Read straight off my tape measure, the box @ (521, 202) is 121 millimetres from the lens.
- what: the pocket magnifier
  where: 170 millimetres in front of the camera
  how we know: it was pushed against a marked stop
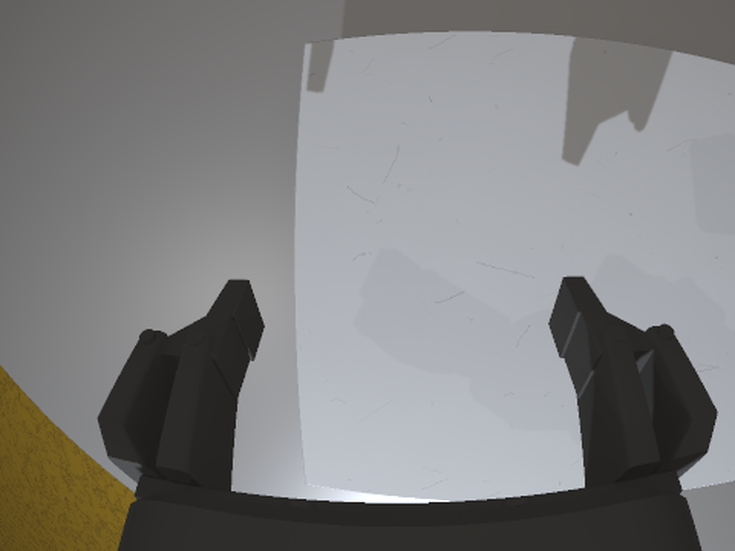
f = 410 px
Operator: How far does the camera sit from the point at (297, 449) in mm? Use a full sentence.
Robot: The point at (297, 449) sits 193 millimetres from the camera.
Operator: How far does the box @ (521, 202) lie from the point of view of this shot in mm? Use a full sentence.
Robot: The camera sees the box @ (521, 202) at a depth of 121 millimetres.
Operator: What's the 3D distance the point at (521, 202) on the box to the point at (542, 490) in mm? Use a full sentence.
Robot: Going straight from the point at (521, 202) on the box to the point at (542, 490) covers 103 millimetres.
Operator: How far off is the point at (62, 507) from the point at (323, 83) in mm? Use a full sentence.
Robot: The vector from the point at (323, 83) to the point at (62, 507) has a length of 2239 millimetres.
